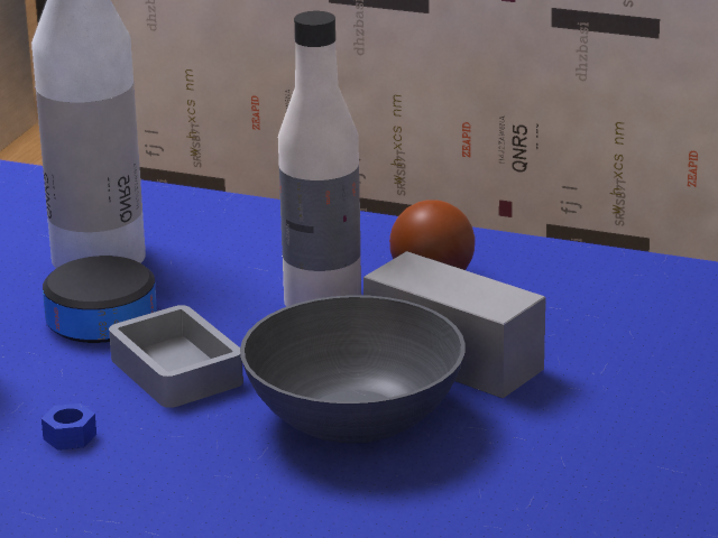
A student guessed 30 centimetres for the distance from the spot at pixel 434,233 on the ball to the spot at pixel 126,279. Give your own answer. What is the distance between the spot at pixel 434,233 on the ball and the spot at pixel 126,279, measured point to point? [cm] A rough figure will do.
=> 24 centimetres.
